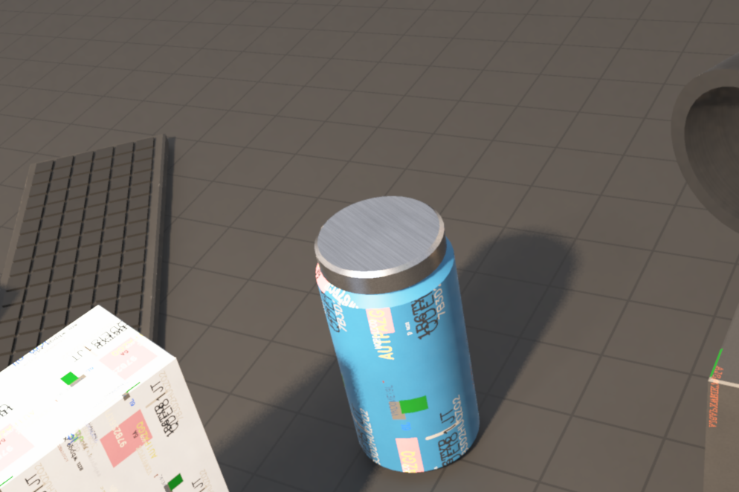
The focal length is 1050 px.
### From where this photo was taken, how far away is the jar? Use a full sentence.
The camera sees the jar at a depth of 53.2 centimetres.

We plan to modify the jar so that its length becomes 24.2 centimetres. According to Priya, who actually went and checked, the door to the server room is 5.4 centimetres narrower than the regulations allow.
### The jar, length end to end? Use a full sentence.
Along its longest axis, the jar measures 15.9 centimetres.

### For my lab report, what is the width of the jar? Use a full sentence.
The jar has a width of 7 centimetres.

